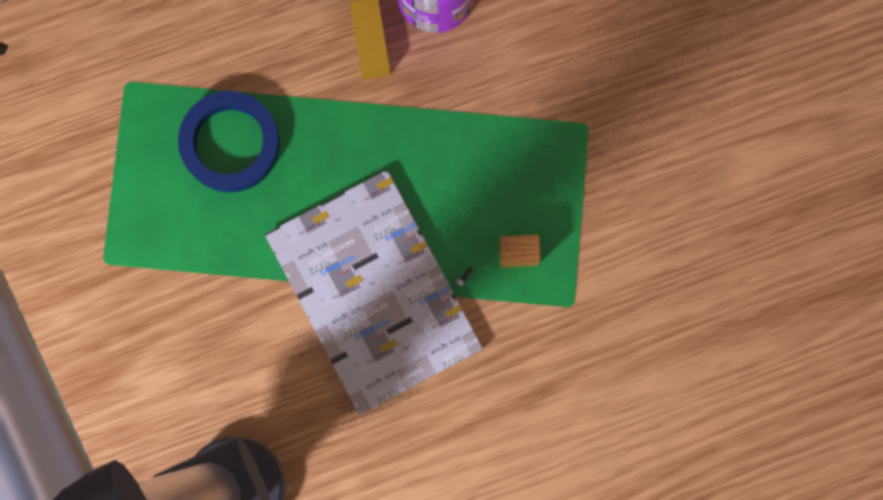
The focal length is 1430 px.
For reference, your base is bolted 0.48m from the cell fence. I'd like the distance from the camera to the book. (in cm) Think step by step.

True size ≈ 14.9 cm
Edges: (312, 324), (434, 259)
Apparent size = √((434 − 312)² + (324 − 259)²) = 138 px
Distance from the camera = focal length × true size ÷ apparent size = 1430 × 14.9 ÷ 138 = 154.4 cm
